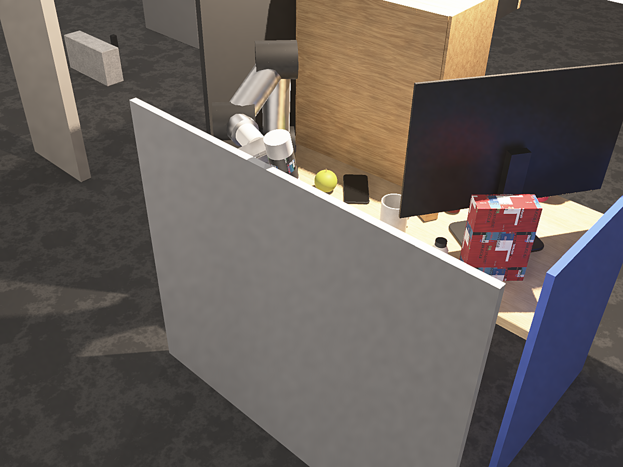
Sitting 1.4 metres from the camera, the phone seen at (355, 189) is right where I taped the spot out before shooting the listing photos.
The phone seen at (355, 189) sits 1.4 metres from the camera.
